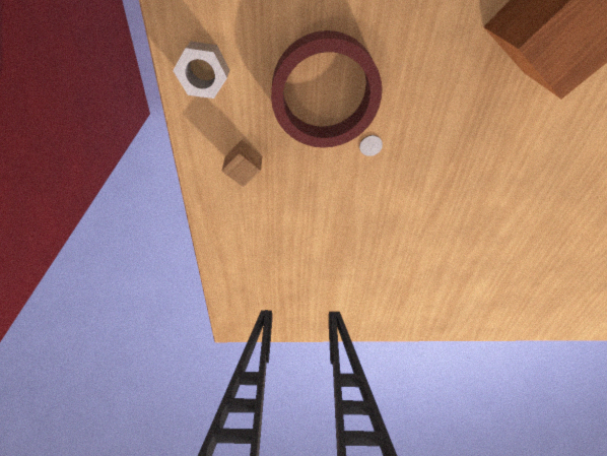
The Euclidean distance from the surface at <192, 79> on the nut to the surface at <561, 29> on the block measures 28 centimetres.
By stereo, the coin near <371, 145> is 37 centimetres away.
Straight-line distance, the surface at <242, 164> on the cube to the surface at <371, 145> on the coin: 13 centimetres.
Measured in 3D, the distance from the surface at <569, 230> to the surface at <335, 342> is 48 centimetres.
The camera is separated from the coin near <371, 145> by 37 centimetres.
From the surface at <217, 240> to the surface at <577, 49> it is 38 centimetres.
